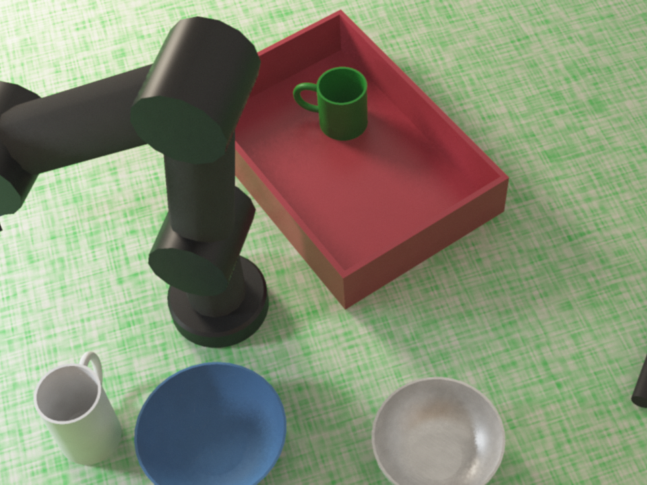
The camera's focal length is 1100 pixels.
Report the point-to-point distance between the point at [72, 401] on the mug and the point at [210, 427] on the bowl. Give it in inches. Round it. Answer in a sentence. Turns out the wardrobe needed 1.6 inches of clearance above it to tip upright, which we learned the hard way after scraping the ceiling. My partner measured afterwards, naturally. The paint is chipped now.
It comes to 6 inches.

